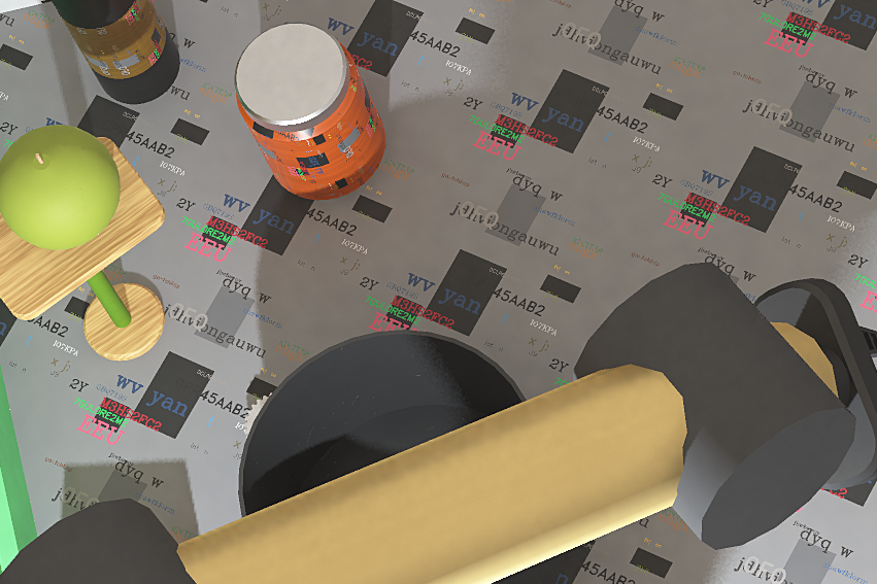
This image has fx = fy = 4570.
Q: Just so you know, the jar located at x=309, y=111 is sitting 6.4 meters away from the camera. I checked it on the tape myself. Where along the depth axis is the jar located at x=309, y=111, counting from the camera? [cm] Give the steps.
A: Depth = 640.0 cm (given)
So the depth is 640.0 cm.
